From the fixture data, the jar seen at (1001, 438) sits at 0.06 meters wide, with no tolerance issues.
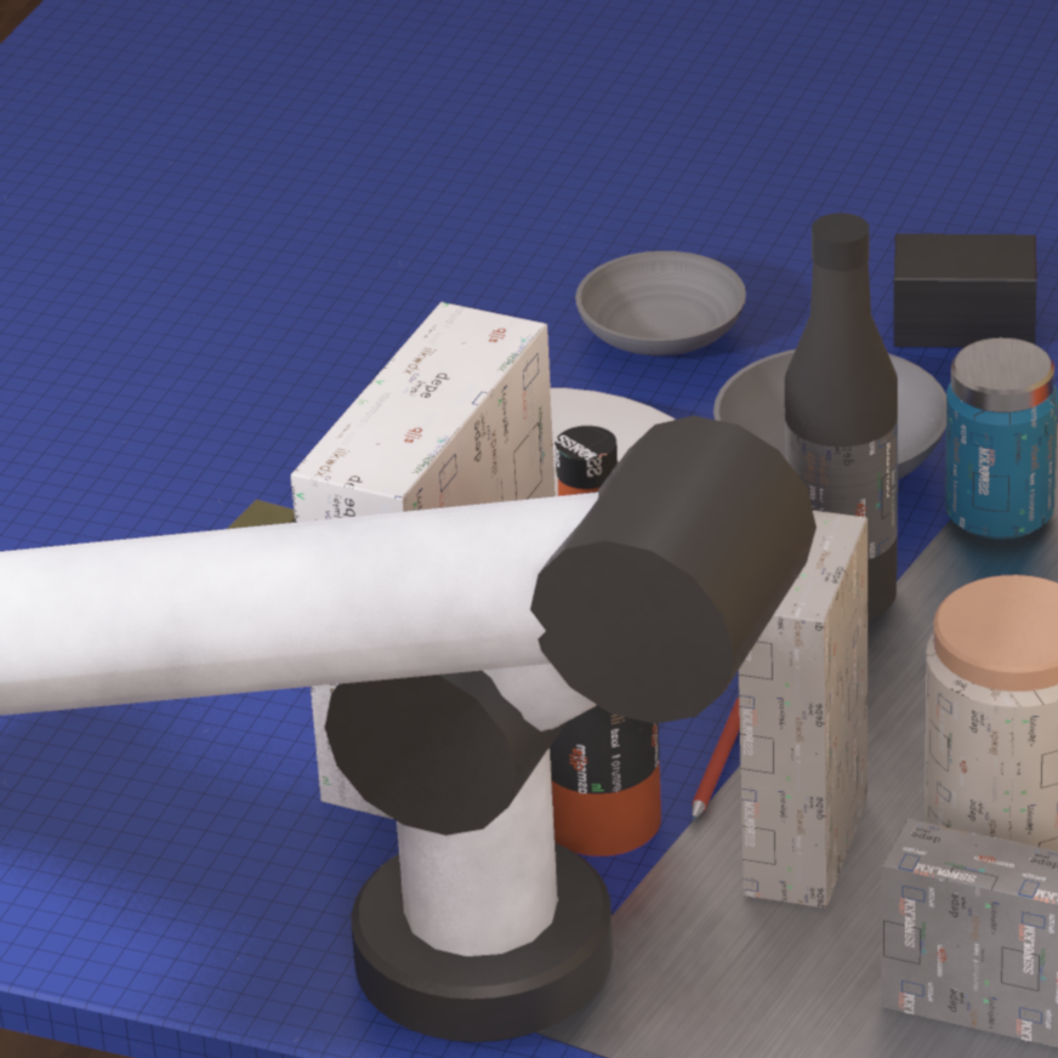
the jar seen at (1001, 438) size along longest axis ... 0.11 meters
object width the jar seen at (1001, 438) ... 0.06 meters
